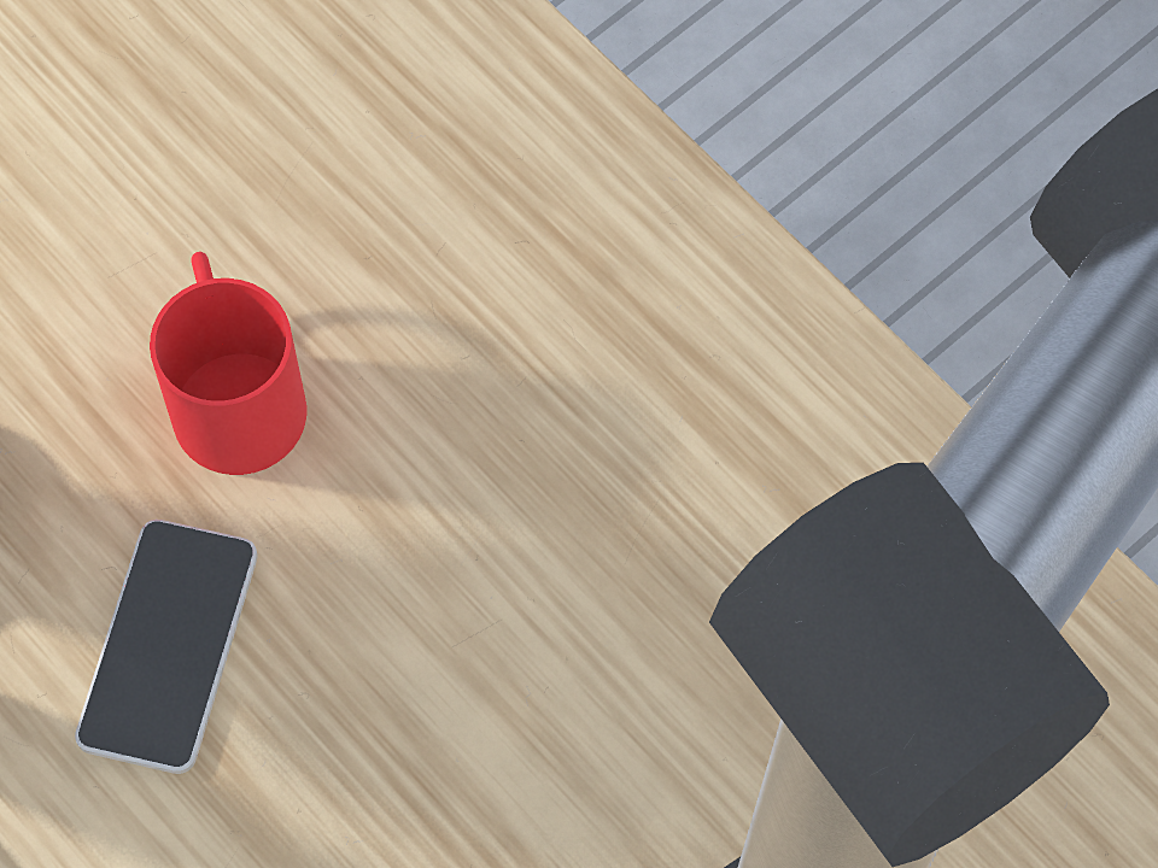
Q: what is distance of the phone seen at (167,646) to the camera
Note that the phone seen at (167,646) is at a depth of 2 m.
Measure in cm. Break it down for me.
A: Distance from the camera ≈ 200.0 cm (your figure)
Answer: 200.0 cm
